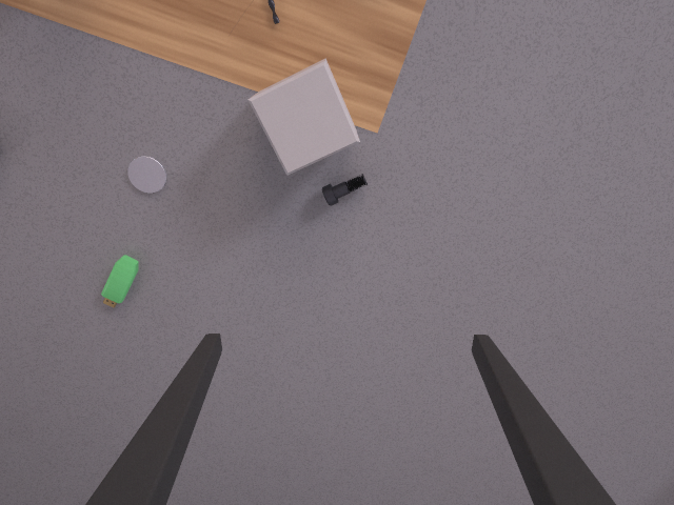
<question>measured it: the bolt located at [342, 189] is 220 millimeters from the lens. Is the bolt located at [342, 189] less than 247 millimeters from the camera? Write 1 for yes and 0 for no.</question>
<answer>1</answer>
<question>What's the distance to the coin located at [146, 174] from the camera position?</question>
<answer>about 222 millimeters</answer>
